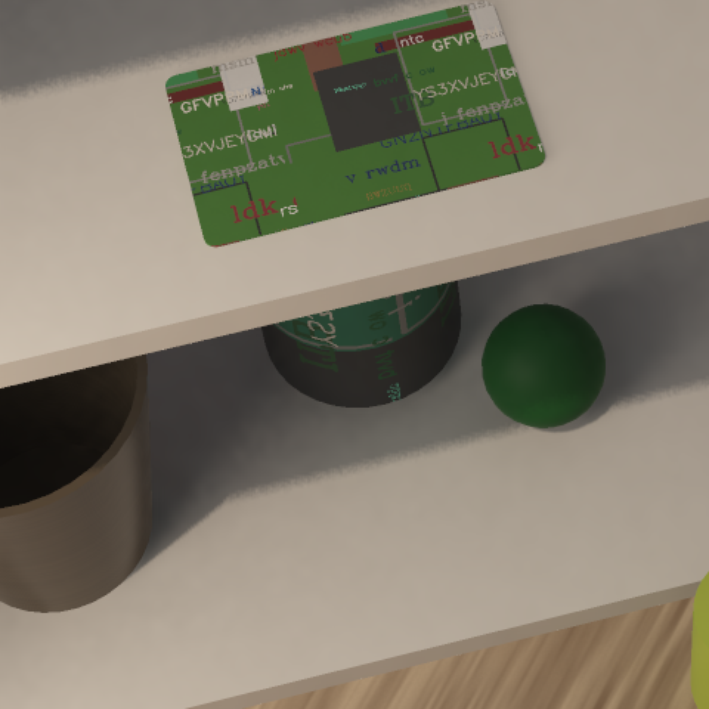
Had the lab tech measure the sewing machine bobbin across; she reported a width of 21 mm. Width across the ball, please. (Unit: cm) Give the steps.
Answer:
Distance from the camera ≈ 80.9 cm
Opposite edges: (482, 366), (604, 366)
Span in the image = 604 − 482 = 122 px
Focal length ≈ 2550 px
Real span = distance from the camera × span in the image ÷ focal length = 80.9 × 122 ÷ 2550 = 3.9 cm
